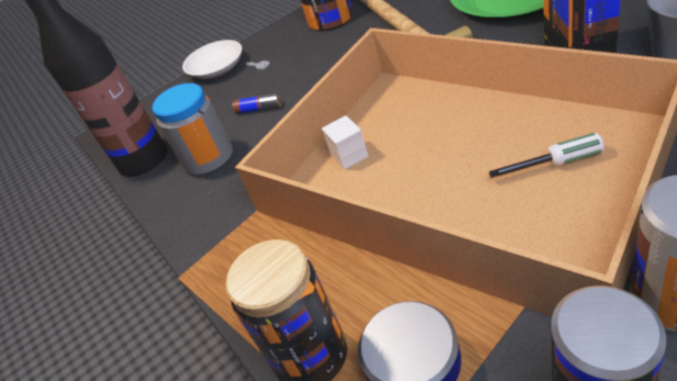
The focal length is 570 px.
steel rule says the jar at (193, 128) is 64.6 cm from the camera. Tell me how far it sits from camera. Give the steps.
Distance ≈ 64.6 cm (from the question)
There's nothing to calculate: the depth is 64.6 cm.
